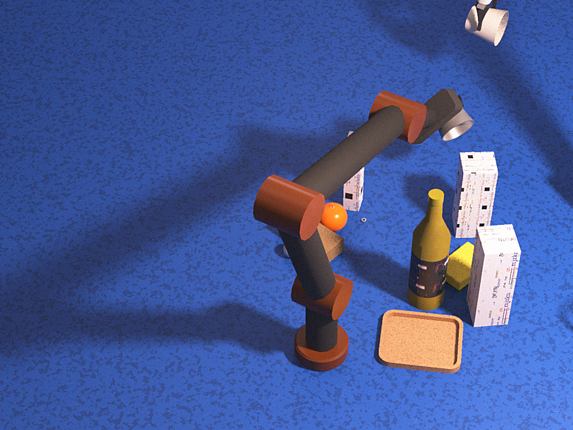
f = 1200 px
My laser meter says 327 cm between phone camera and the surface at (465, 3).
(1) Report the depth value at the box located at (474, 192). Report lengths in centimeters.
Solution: 254
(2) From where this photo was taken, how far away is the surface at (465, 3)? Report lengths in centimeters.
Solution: 327
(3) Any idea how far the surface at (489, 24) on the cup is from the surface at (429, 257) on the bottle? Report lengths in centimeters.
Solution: 64
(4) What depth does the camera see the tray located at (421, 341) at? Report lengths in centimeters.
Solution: 243
